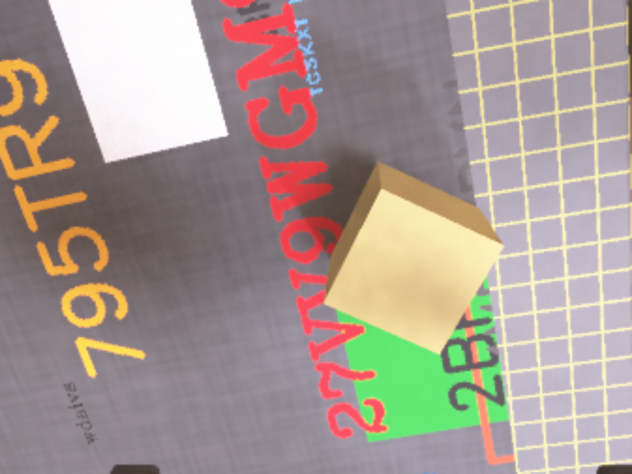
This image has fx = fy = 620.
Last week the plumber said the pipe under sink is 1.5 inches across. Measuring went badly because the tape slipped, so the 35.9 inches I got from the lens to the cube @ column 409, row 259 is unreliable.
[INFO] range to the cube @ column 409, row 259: 7.7 inches
